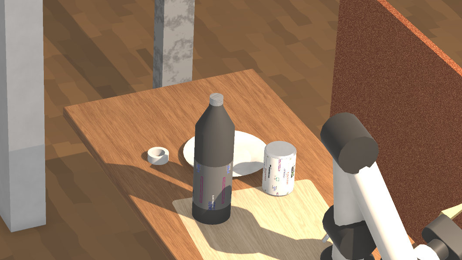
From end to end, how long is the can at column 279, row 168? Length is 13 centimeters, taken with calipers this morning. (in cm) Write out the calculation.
True size = 13.0 cm (as stated)
There's nothing to calculate: the length is 13.0 cm.
